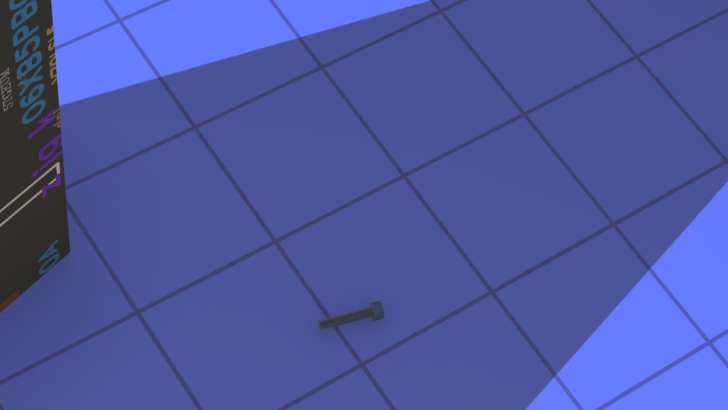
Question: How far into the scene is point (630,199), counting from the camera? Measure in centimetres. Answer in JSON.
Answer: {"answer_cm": 49.6}

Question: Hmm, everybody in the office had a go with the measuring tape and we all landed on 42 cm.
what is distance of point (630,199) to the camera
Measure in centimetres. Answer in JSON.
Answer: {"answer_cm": 42}

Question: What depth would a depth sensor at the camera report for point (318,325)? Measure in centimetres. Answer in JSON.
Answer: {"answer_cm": 39}

